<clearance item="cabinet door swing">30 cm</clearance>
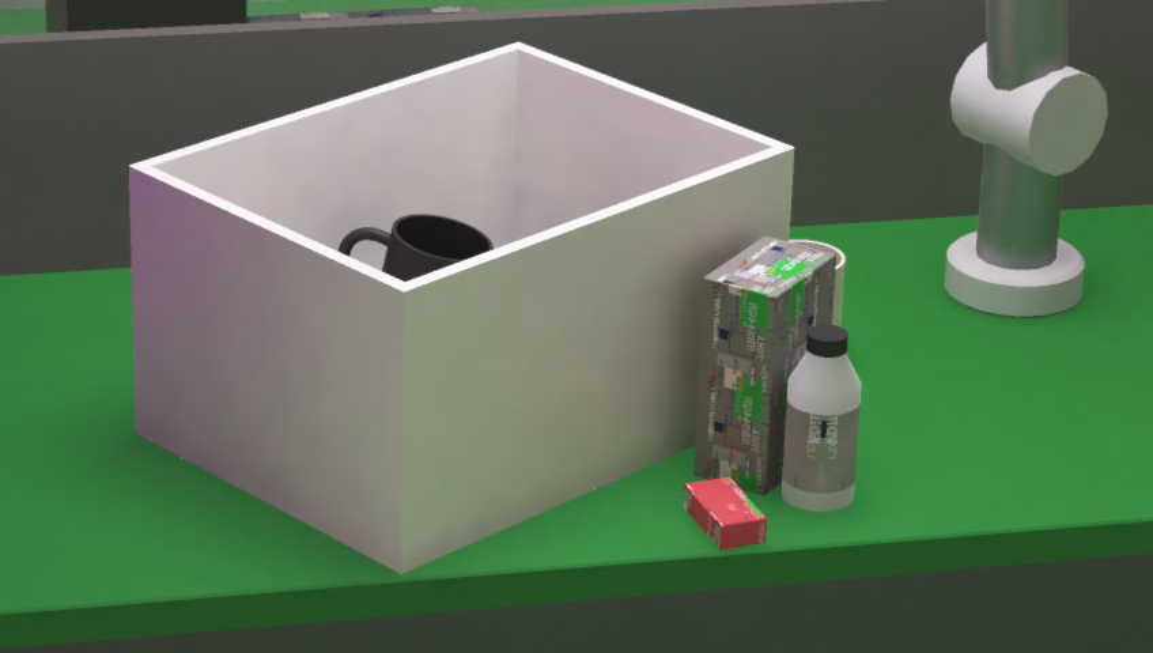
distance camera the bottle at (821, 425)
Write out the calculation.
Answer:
True size: about 5.3 cm
Edges: (787, 415), (859, 419)
Size in the image = sqrt((859 - 787)^2 + (419 - 415)^2) = 72 px
Focal length: about 3610 px
Distance = focal length * true size / size in the image = 3610 * 5.3 / 72 = 265.7 cm
